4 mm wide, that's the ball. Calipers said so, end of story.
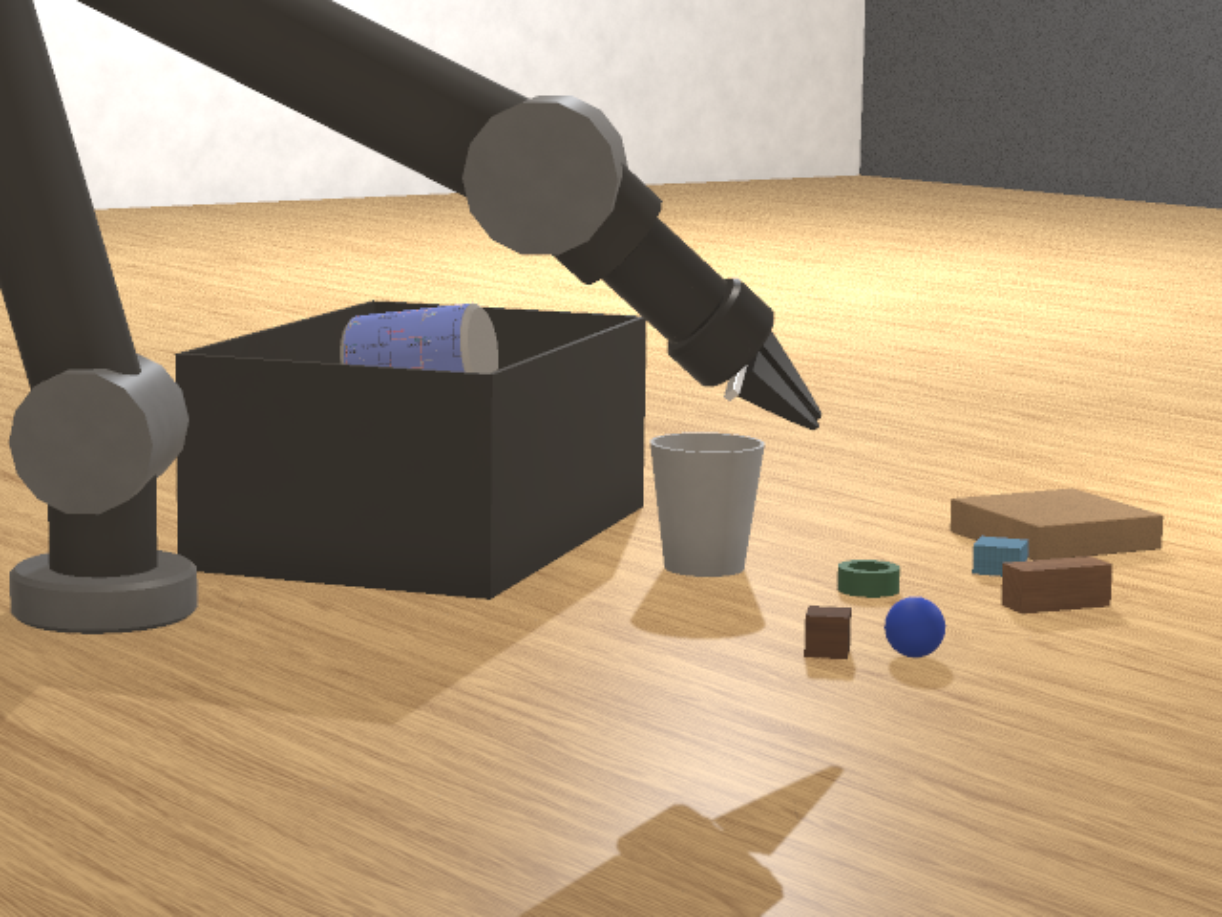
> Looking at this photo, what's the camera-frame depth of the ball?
Maybe 177 centimeters.
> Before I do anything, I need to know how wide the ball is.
Roughly 4 centimeters. The 4 mm figure must have the wrong number or unit.
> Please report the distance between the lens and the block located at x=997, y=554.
It's about 204 centimeters away.
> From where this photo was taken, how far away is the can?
The camera is 204 centimeters from the can.
